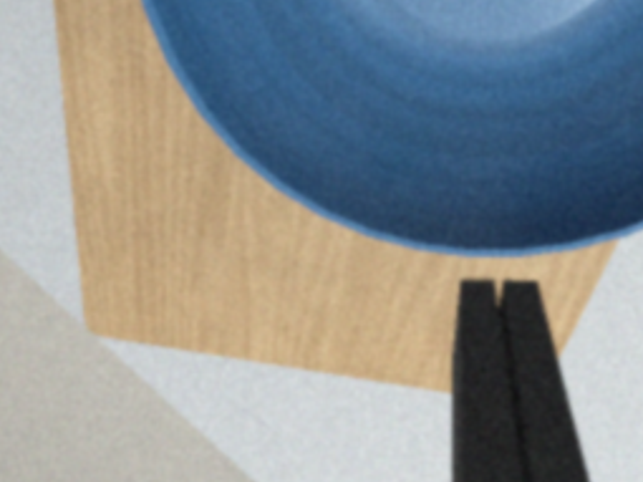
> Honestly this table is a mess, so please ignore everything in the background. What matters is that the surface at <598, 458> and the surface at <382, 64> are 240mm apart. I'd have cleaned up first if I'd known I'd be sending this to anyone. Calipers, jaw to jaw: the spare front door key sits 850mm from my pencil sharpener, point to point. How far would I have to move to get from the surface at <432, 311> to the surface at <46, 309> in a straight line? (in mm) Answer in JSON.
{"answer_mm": 1081}
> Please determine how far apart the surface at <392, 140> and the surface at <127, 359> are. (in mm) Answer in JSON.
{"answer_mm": 183}
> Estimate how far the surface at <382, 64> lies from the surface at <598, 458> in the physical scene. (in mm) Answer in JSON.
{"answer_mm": 240}
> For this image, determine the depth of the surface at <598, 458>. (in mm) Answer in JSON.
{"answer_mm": 394}
